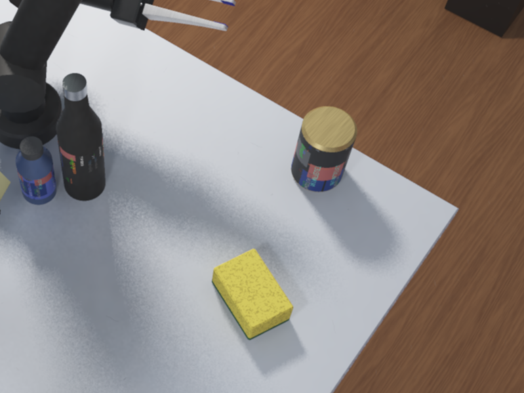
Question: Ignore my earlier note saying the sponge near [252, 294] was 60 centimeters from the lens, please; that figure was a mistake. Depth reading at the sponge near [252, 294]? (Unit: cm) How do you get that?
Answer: Physical size ≈ 7.3 cm
Edge pixels: (228, 308), (275, 278)
Apparent size = √((275 - 228)² + (308 - 278)²) = 56 px
Focal length ≈ 940 px
Depth = focal length × physical size / apparent size = 940 × 7.3 / 56 = 122.5 cm
